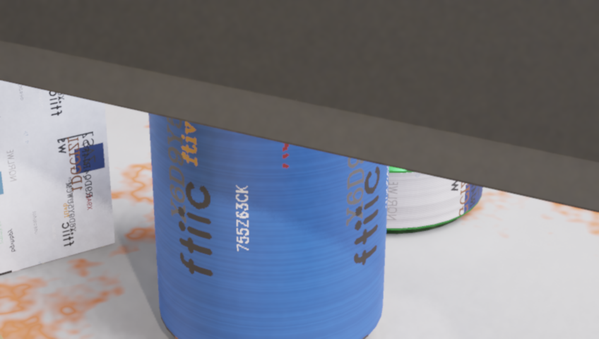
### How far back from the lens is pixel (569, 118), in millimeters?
230 mm.

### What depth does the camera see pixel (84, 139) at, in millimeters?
446 mm.

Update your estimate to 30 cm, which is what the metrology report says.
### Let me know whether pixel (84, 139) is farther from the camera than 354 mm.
No.

